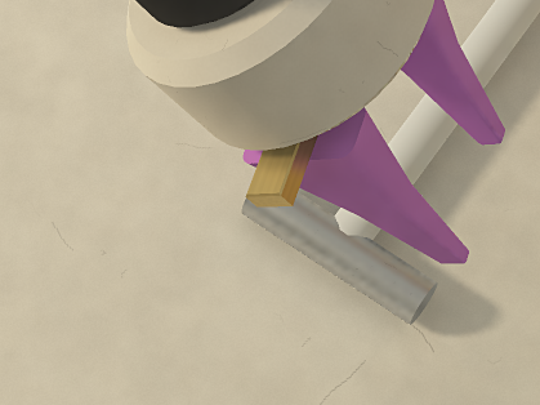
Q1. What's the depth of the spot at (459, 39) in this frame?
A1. It's about 83.3 cm away.

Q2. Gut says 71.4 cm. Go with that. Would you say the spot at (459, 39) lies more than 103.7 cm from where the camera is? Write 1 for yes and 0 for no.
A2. 0

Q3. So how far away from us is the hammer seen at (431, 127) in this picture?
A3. Somewhere near 78.6 cm.

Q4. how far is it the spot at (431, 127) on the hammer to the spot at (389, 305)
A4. Somewhere around 10.3 cm.

